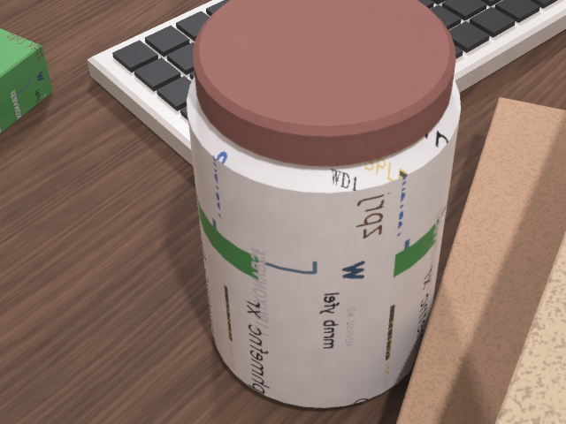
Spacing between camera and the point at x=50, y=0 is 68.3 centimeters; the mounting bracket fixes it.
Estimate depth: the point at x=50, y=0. 68.3 centimeters
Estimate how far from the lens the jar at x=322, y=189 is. 34.5 centimeters
